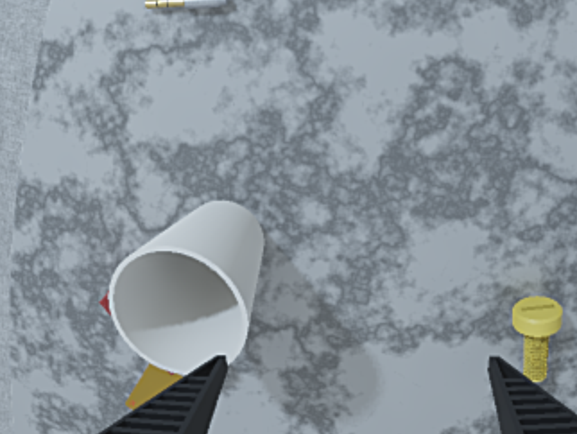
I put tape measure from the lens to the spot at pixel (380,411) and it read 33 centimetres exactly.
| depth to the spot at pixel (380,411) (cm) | 33 |
